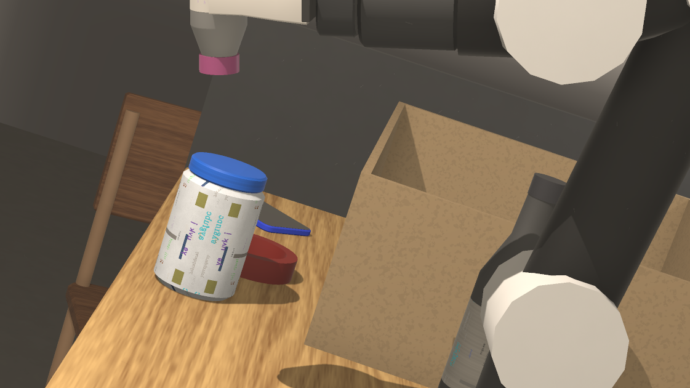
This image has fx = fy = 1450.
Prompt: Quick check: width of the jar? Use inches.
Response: About 3.1 inches.

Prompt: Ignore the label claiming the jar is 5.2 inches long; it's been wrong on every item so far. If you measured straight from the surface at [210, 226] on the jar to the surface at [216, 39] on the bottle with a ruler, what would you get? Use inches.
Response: About 12.7 inches.

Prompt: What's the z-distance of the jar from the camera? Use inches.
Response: About 53.3 inches.

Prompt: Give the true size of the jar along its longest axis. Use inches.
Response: About 5.4 inches.

